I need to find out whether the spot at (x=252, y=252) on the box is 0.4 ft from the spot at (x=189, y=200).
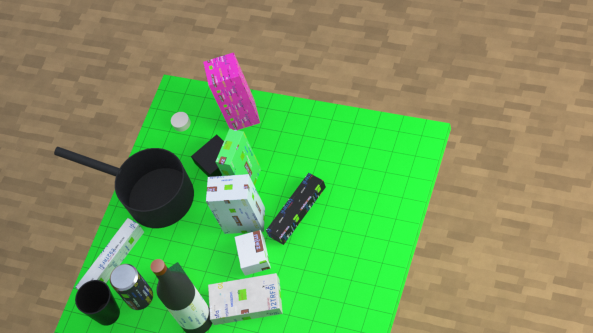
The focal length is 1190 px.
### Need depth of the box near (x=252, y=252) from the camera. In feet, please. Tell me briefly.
That's 8.9 ft.

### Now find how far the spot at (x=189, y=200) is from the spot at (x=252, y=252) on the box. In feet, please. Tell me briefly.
I get 0.8 ft.

